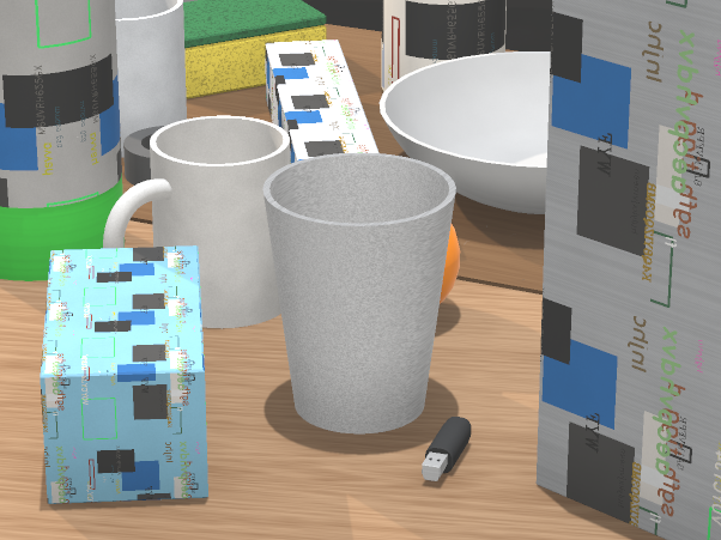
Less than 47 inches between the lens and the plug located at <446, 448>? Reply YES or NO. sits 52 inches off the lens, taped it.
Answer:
NO
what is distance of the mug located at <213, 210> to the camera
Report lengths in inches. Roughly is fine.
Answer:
About 58 inches
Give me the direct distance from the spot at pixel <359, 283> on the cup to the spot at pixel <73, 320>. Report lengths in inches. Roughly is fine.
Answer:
About 6 inches
